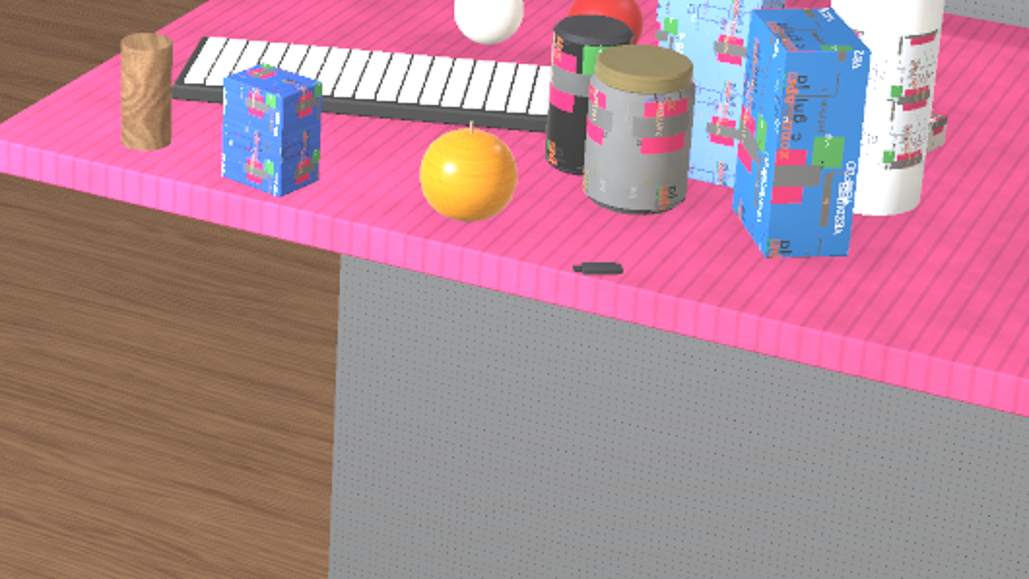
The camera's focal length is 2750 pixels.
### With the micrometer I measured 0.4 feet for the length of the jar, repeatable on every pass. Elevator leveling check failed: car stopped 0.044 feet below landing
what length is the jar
0.4 feet.

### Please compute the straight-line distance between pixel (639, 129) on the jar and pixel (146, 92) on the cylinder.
1.2 feet.

